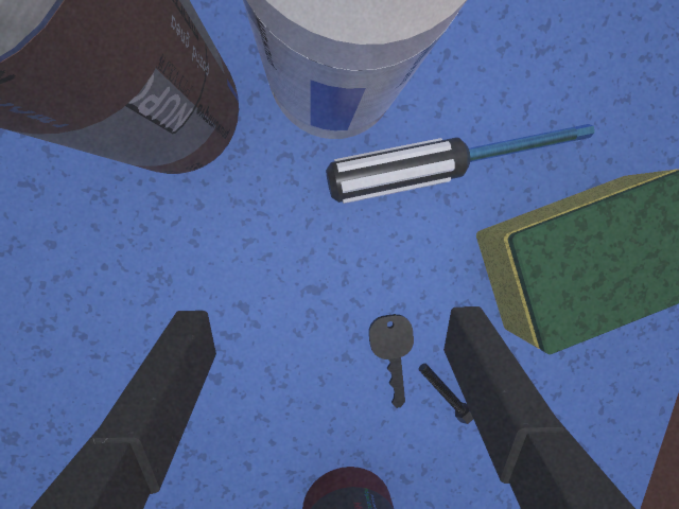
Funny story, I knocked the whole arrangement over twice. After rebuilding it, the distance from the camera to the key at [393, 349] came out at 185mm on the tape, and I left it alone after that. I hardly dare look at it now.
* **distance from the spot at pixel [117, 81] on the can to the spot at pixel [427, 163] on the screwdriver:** 122mm
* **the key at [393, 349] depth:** 185mm
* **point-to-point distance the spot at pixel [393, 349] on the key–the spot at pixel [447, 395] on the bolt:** 39mm
